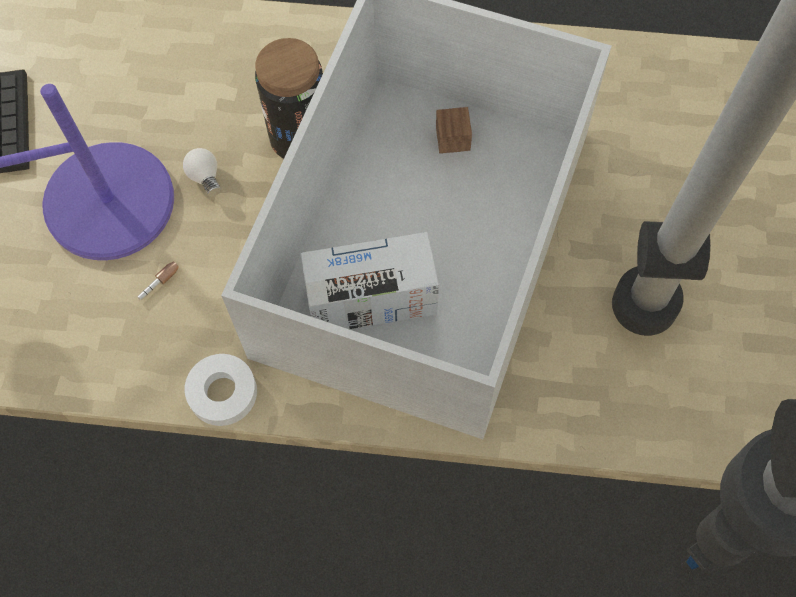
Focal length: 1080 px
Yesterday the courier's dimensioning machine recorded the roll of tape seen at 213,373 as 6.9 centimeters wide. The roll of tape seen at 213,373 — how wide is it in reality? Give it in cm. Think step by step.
Actual span = 6.9 cm (as stated)
Answer: 6.9 cm
